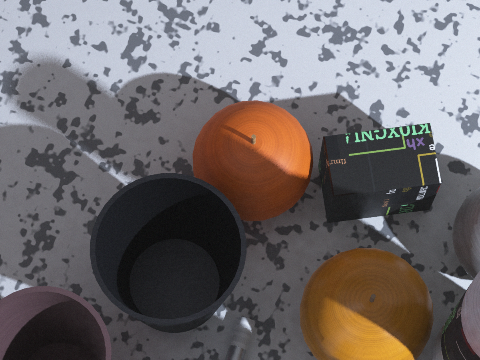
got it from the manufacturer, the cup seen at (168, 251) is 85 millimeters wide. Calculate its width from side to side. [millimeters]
85 millimeters
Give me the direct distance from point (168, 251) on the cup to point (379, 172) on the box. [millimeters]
137 millimeters
